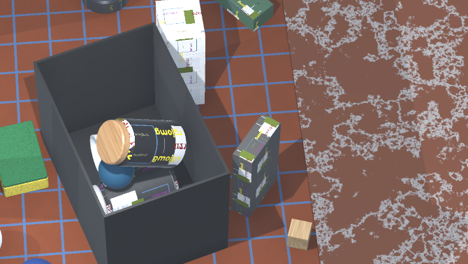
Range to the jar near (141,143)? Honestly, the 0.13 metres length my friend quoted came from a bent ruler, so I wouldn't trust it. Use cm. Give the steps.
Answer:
Actual span ≈ 14.0 cm
Edge pixels: (96, 141), (185, 144)
Span in pixels = √((185 - 96)² + (144 - 141)²) = 89 px
Focal length ≈ 1860 px
Distance = focal length · actual span / span in pixels = 1860 · 14.0 / 89 = 292.6 cm
